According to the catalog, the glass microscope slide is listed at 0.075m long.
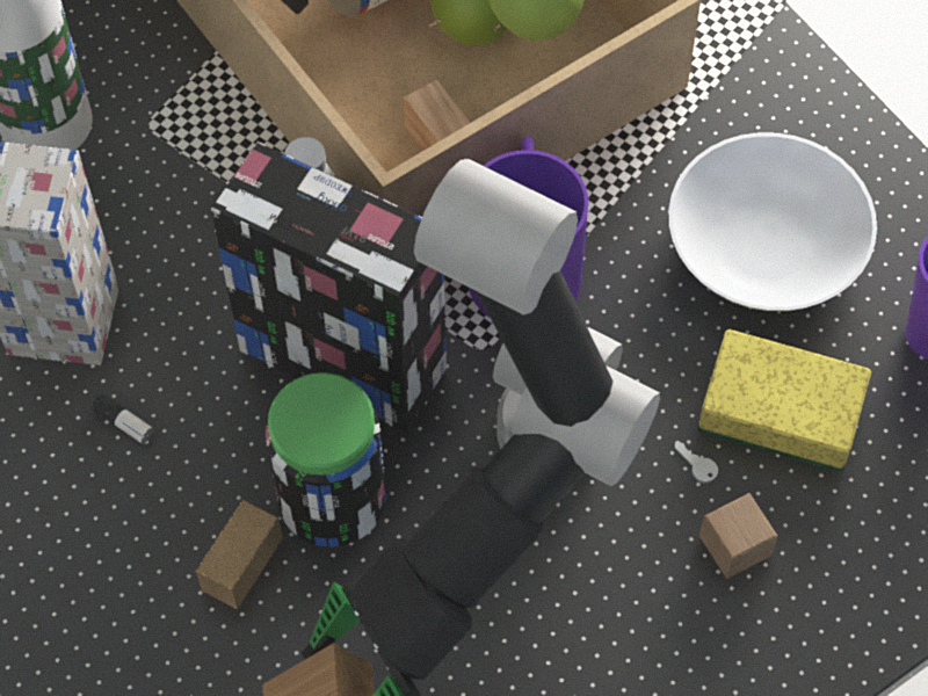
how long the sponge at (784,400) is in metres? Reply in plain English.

The overall length of the sponge at (784,400) works out to 0.1m.

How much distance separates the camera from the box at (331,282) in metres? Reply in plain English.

The range from the camera to the box at (331,282) is 1.5m.

